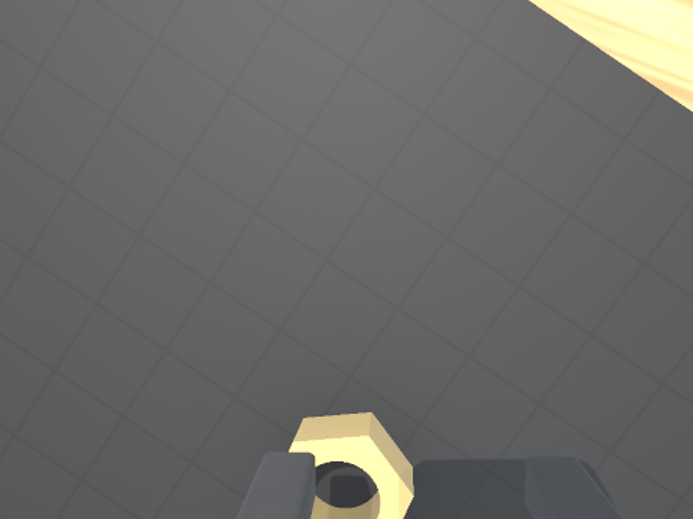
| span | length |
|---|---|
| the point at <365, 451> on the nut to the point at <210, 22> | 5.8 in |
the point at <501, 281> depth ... 8.4 in.
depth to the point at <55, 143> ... 8.7 in.
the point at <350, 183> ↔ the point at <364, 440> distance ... 3.3 in.
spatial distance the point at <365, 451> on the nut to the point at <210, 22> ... 5.8 in.
